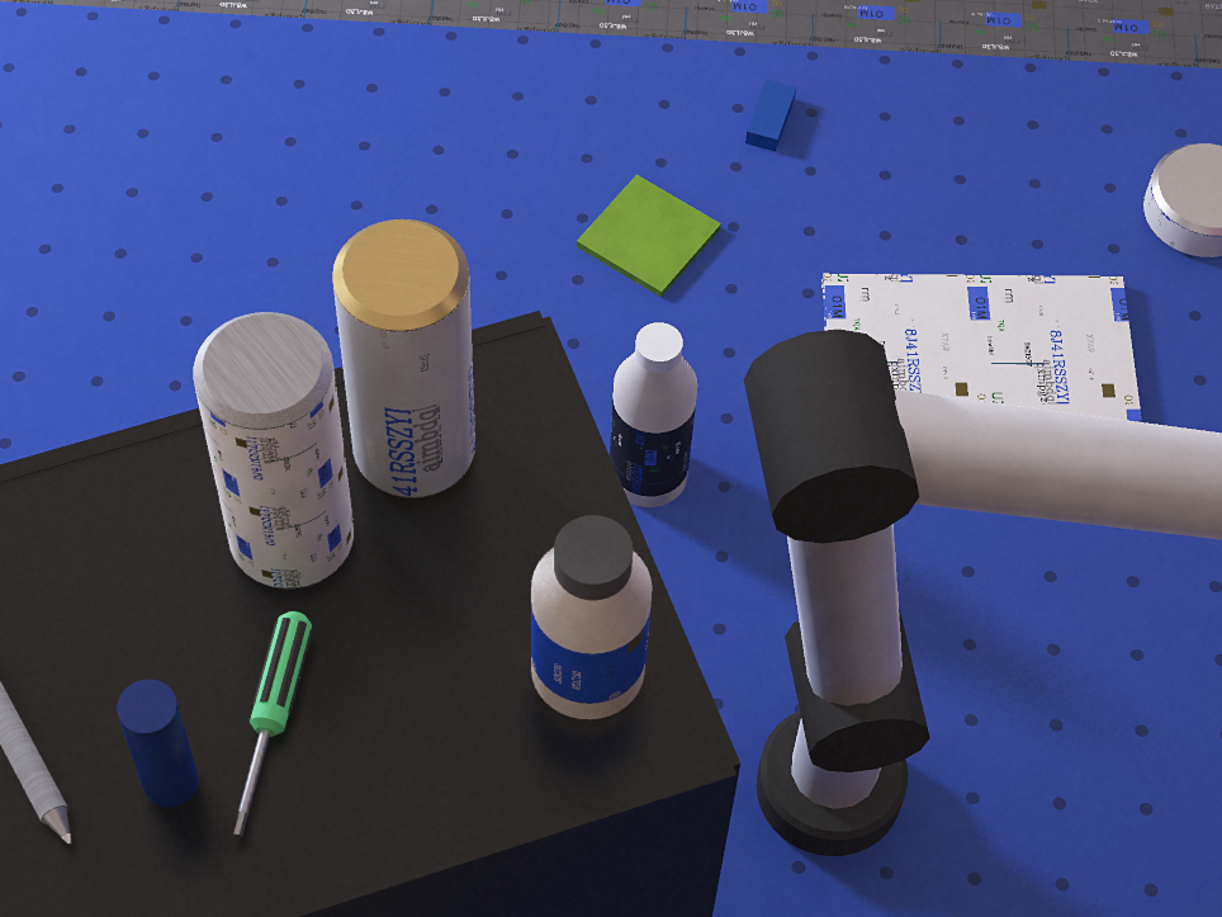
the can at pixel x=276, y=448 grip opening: 0.051 m
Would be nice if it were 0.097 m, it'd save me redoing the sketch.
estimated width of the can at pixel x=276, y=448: 0.051 m
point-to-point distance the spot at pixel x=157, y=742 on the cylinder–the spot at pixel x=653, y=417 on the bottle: 0.713 m
